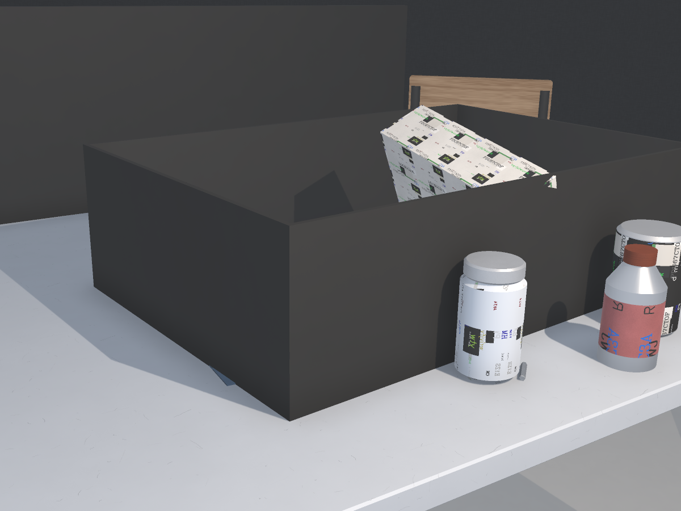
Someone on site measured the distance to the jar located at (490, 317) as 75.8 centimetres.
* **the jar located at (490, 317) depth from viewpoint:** 75.8 centimetres
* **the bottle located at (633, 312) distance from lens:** 79.6 centimetres
